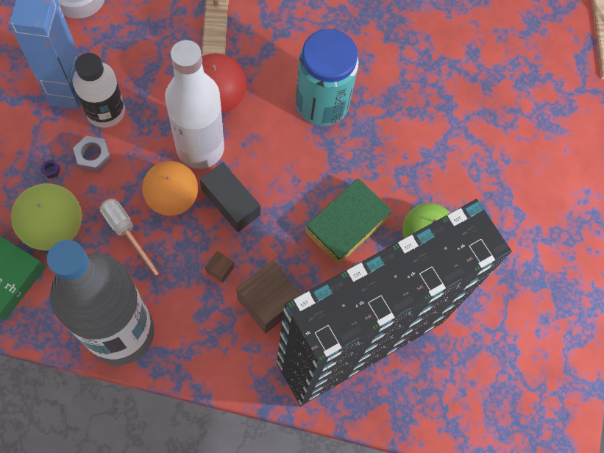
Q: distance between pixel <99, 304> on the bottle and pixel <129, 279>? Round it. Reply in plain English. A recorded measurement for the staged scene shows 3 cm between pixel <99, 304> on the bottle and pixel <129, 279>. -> 3 cm, as you mentioned.
